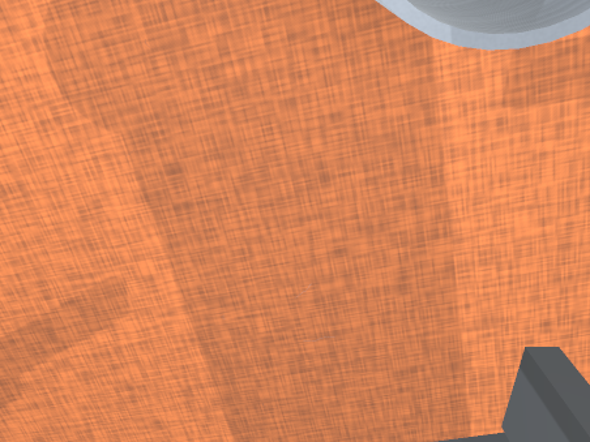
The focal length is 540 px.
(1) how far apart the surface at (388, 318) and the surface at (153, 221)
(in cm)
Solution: around 12.2 cm
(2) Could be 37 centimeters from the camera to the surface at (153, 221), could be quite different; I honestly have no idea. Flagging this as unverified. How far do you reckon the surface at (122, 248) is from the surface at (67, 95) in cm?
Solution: around 7.3 cm
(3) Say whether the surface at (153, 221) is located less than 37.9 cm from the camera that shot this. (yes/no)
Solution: yes
